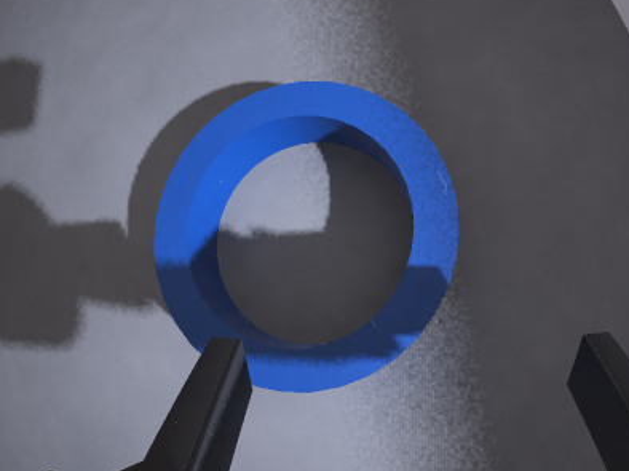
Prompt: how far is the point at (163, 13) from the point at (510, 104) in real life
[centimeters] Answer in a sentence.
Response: A straight line from the point at (510, 104) to the point at (163, 13) would be 17.8 cm long.

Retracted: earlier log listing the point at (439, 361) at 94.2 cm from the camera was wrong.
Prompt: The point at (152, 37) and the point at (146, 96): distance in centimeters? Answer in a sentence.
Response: The direct distance between the point at (152, 37) and the point at (146, 96) works out to 3.6 cm.

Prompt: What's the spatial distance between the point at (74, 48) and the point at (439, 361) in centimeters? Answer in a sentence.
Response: A straight line from the point at (74, 48) to the point at (439, 361) would be 25.3 cm long.

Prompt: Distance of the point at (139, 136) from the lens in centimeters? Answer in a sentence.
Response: The range from the camera to the point at (139, 136) is 18.9 cm.

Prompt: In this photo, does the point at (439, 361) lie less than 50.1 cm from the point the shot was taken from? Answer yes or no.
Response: Yes

